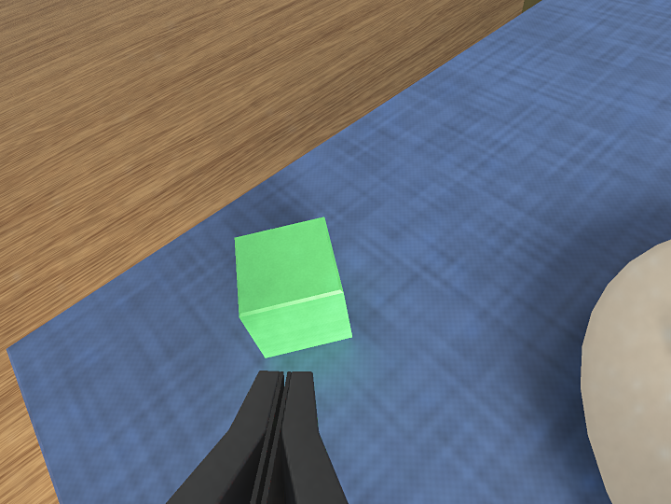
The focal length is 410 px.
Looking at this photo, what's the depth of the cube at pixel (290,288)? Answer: 13.8 cm
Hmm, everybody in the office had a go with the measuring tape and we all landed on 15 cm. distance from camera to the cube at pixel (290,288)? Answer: 15 cm
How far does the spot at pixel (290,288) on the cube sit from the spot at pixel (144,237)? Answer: 118.5 cm
